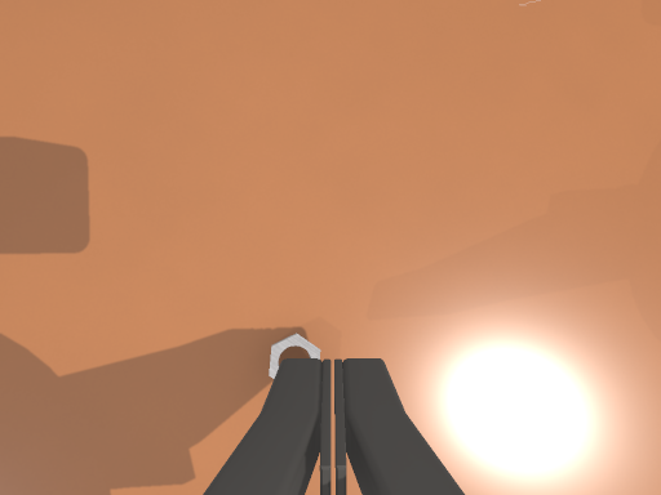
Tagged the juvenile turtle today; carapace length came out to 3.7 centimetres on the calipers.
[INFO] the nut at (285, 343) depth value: 12.8 centimetres
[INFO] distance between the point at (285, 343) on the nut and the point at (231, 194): 4.5 centimetres
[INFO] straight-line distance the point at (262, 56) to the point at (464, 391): 11.3 centimetres
